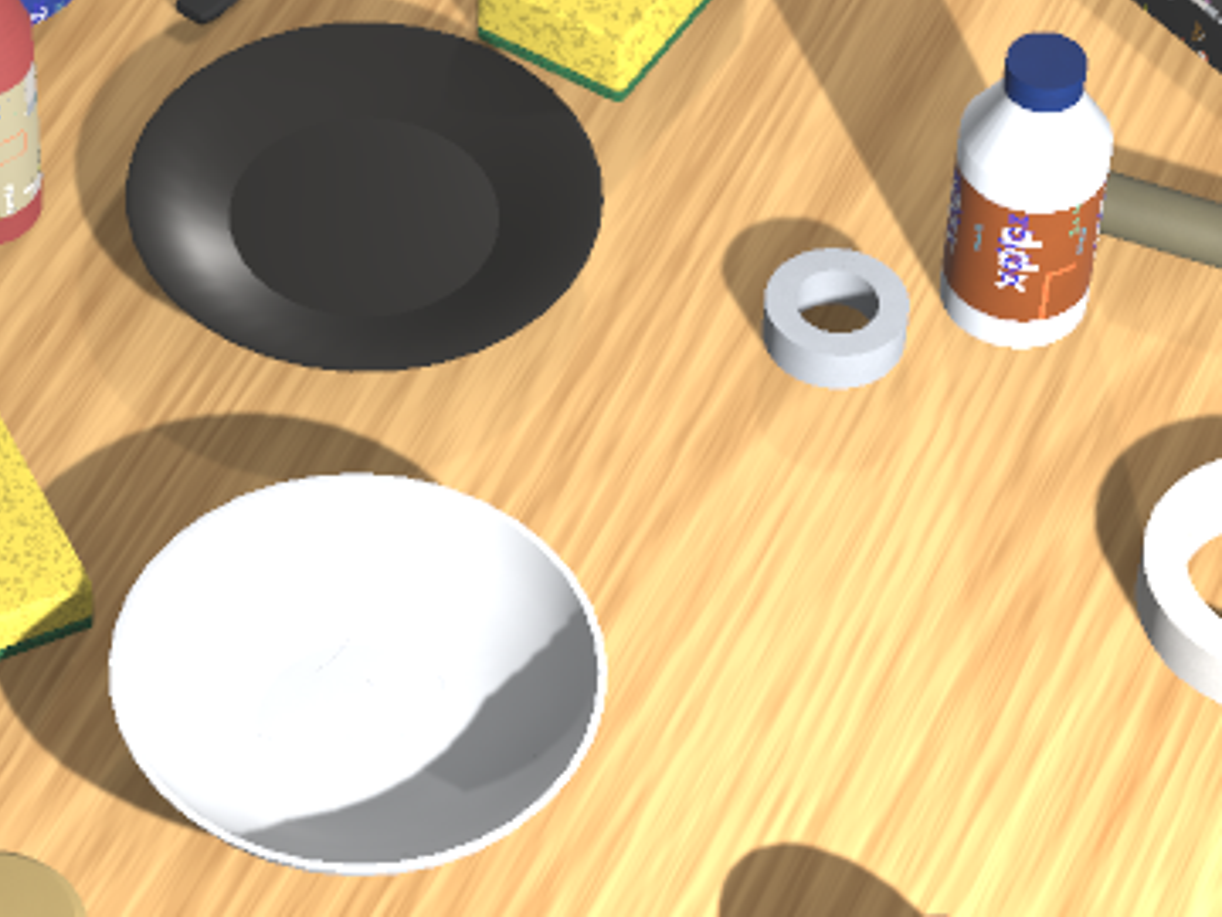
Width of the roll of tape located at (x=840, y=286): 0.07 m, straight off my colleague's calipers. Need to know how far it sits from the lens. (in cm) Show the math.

Actual size ≈ 7.0 cm (from the question)
Edge pixels: (765, 317), (908, 317)
Size in pixels = 908 − 765 = 143 px
Focal length ≈ 5010 px
Distance = focal length × actual size ÷ size in pixels = 5010 × 7.0 ÷ 143 = 245.2 cm
